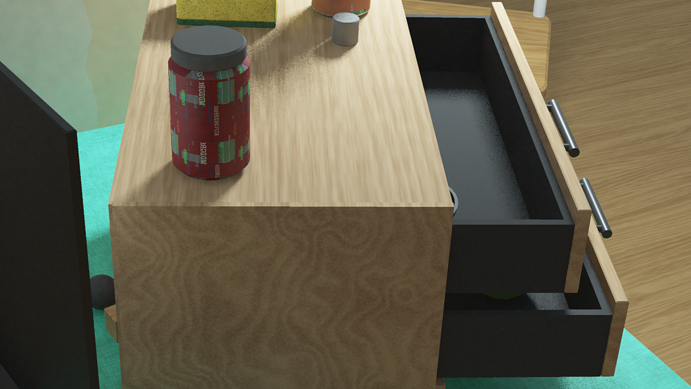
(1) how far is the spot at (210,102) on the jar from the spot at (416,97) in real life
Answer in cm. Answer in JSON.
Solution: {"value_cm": 26.4}
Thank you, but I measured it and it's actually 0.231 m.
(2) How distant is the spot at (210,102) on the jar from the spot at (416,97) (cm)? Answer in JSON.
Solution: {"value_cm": 23.1}
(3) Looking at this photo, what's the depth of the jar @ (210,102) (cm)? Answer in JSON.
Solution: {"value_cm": 84.8}
